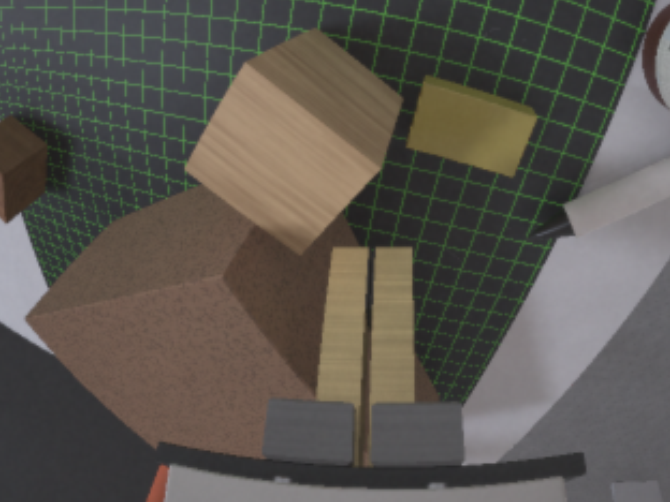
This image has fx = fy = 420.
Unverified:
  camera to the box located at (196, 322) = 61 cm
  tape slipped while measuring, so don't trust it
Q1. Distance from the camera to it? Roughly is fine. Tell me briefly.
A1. Along the camera's viewing axis, the box located at (196, 322) is 15 cm out.

